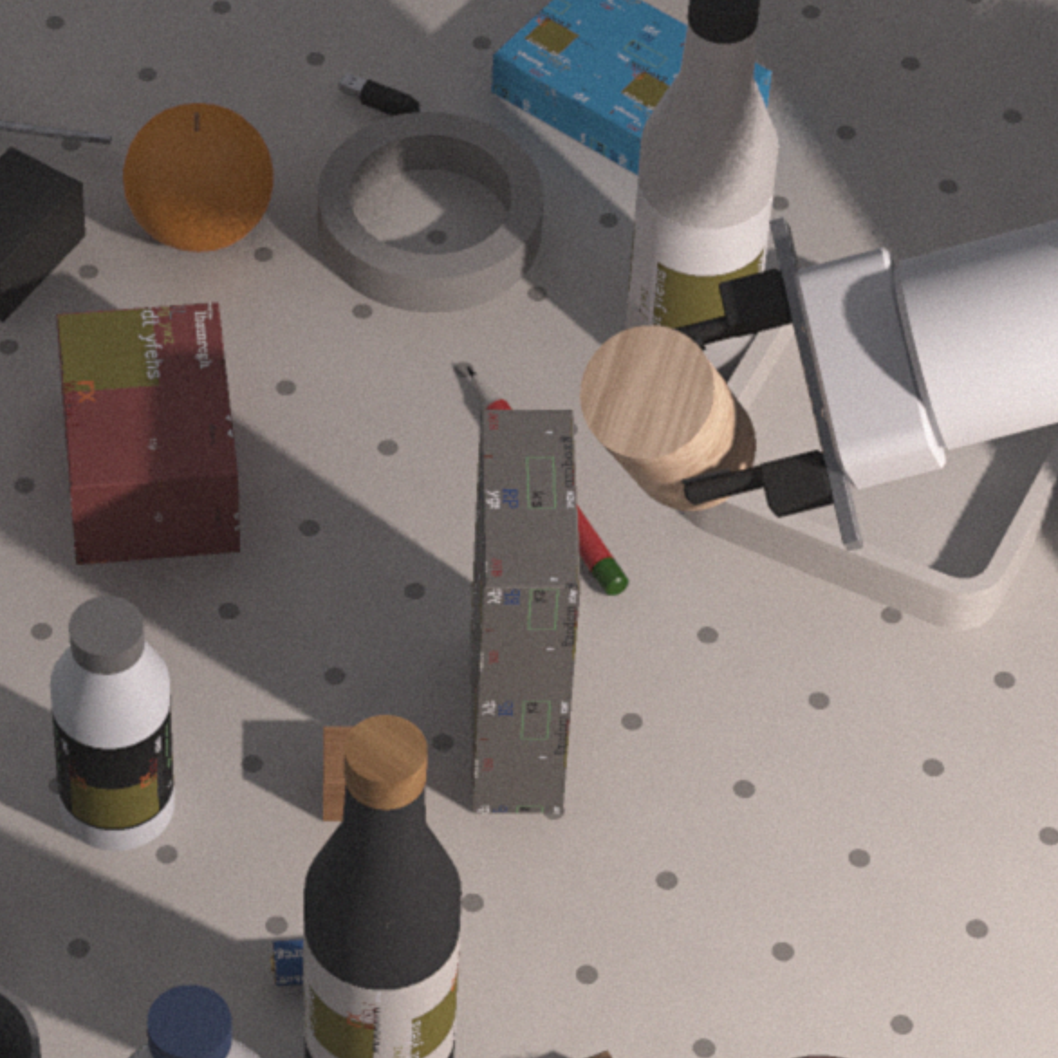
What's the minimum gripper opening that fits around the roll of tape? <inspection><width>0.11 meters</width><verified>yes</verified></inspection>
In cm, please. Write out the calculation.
True size ≈ 11.0 cm, as given
There's nothing to calculate: the width is 11.0 cm.
